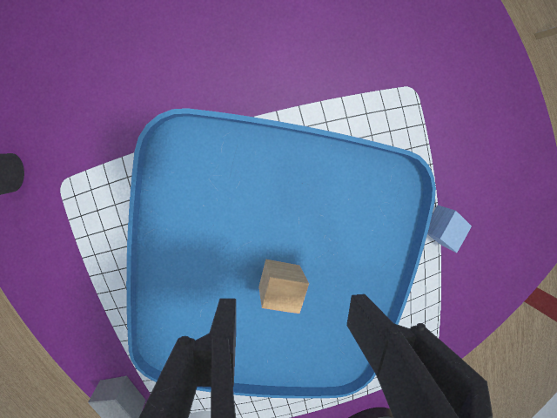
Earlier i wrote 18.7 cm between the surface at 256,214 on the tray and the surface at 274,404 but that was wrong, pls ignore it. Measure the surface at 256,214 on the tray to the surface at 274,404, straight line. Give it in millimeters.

224 millimeters

